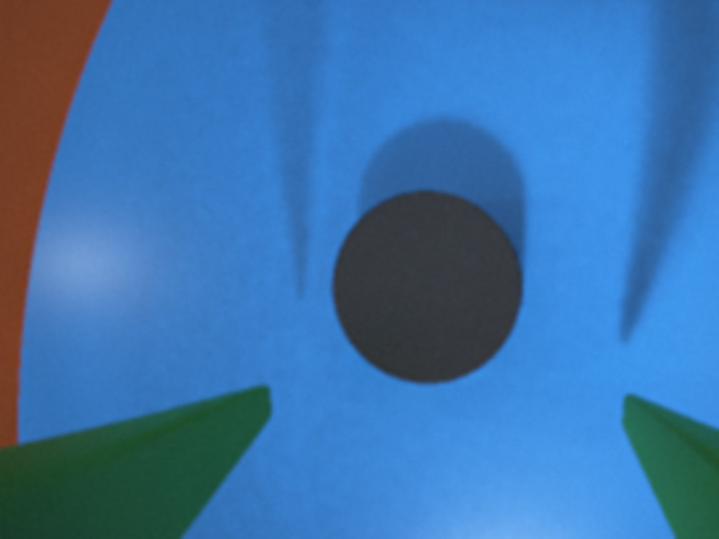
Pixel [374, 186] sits 0.163m from the camera.
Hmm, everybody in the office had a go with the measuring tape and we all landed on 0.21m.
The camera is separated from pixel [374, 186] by 0.21m.
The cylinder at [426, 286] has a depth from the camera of 0.171m.
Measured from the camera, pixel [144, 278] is 0.254m away.
